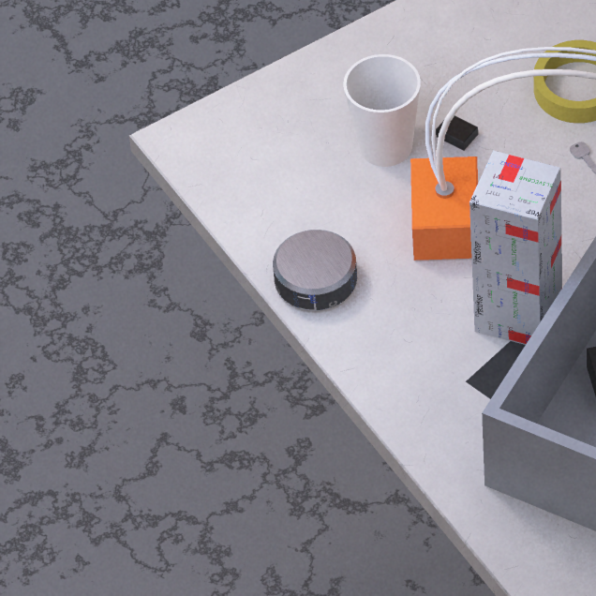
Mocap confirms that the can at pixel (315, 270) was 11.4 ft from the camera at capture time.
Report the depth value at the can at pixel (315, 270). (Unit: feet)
11.4 ft
